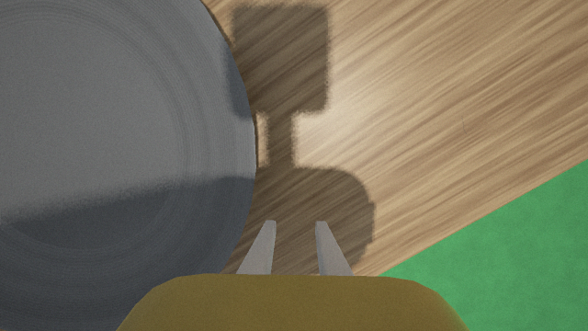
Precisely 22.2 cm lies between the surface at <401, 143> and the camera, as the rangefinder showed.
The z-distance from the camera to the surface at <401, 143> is 22.2 cm.
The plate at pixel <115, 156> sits 22.6 cm from the camera.
